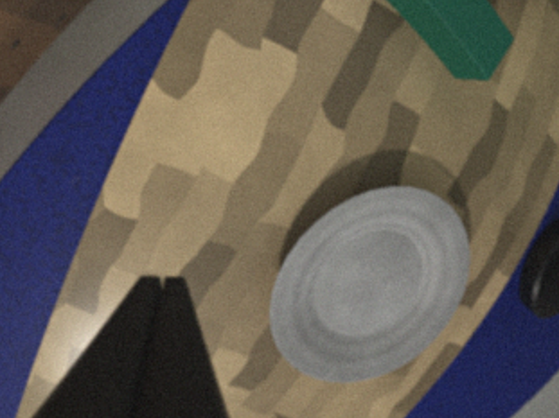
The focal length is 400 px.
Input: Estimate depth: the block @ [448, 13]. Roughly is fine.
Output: 0.18 m.
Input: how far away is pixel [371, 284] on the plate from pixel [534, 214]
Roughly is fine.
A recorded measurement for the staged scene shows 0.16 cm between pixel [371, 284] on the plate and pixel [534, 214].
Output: I think there's been a mix-up: it looks like 0.16 m, not 0.16 cm.
